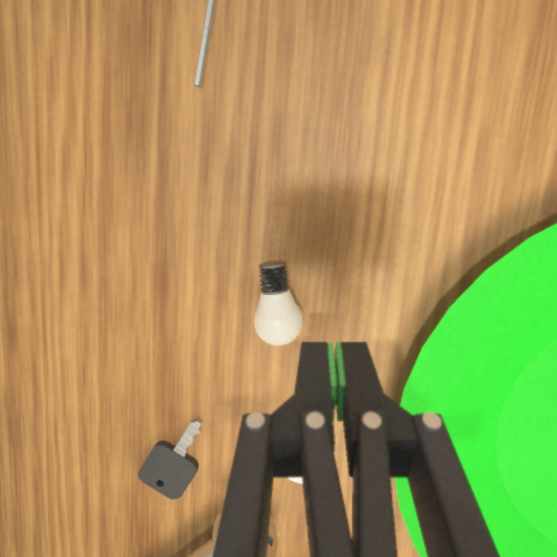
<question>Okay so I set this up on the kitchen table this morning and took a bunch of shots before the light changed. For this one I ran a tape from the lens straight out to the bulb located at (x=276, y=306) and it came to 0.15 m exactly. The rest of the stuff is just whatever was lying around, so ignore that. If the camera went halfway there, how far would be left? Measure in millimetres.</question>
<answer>75 mm.</answer>
